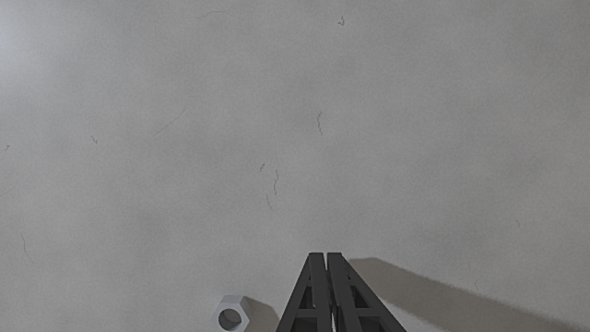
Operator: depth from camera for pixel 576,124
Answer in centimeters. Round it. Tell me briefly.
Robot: Somewhere near 12 cm.
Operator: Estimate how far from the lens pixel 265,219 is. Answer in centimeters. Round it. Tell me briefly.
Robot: Roughly 14 cm from the viewpoint.
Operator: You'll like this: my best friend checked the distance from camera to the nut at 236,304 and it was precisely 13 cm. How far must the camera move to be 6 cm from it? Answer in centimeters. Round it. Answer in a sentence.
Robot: It works out to 7 cm.
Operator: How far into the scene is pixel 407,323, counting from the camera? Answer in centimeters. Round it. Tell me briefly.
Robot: 13 cm.
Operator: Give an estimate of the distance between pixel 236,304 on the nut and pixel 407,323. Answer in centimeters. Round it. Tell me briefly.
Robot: Straight line: 6 cm.
